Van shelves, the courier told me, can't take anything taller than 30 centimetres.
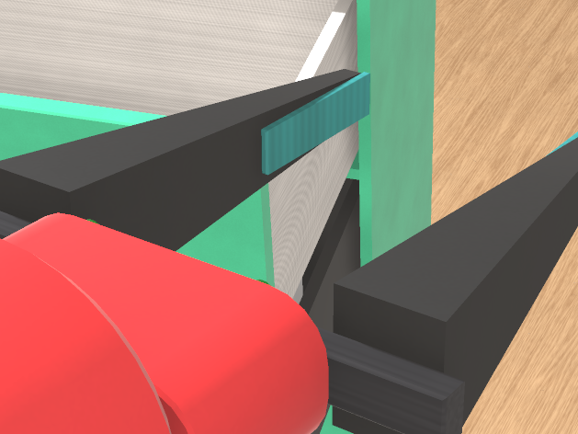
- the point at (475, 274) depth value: 22 centimetres
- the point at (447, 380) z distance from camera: 21 centimetres
